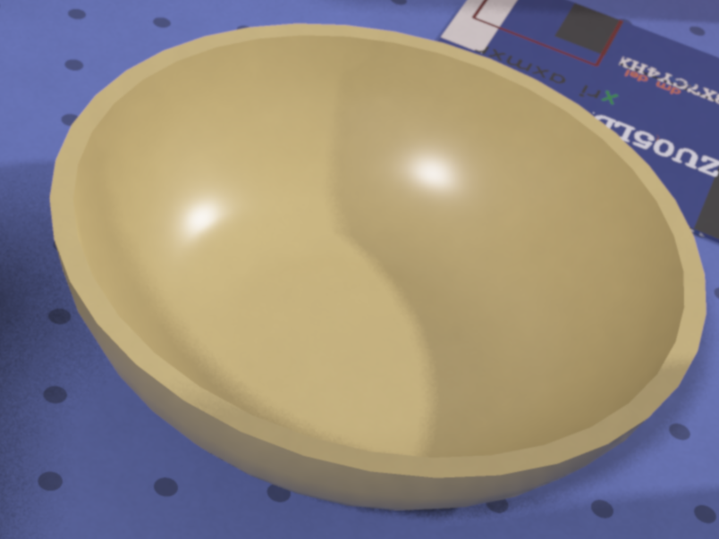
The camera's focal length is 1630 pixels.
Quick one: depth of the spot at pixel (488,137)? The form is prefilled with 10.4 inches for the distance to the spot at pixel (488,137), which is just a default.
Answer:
Estimated at 10 inches.
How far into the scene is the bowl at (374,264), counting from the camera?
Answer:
Looks like 9.8 inches.
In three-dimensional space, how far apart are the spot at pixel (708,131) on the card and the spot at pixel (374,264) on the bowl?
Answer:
Straight line: 3.2 inches.
